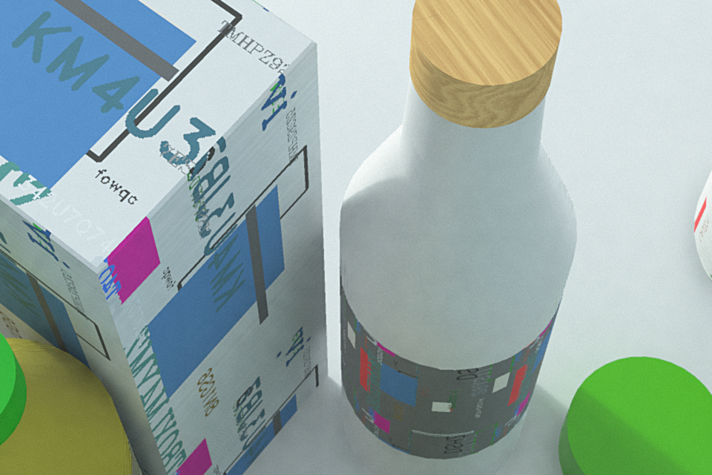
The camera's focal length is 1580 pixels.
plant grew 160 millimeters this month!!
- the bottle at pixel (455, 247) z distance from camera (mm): 365
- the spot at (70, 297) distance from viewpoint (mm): 355
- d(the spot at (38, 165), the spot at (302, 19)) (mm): 271
